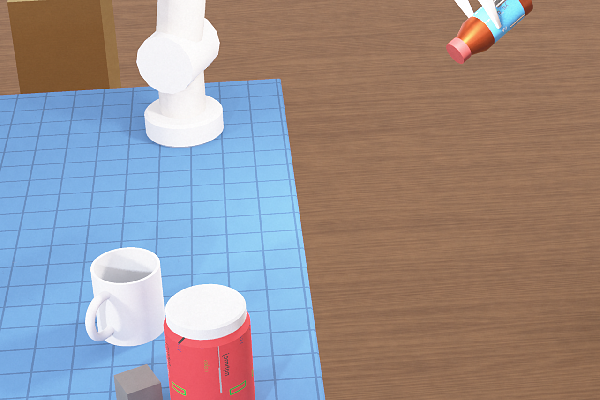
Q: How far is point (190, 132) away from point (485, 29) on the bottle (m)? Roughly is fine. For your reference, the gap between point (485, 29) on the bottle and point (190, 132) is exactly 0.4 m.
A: I get 0.4 m.
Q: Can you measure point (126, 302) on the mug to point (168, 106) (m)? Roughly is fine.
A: Straight line: 0.4 m.
